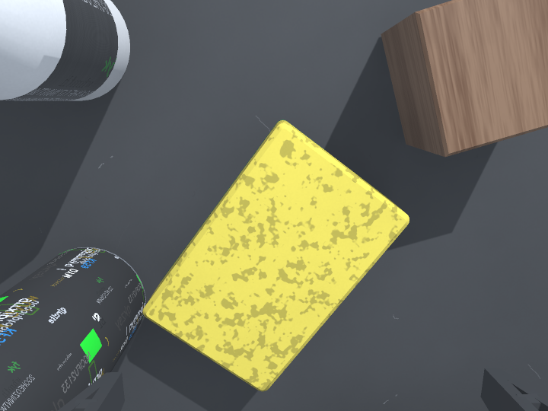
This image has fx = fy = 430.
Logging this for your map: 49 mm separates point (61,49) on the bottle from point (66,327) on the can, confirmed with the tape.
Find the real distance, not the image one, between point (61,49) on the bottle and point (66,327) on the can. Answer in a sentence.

It comes to 49 mm.

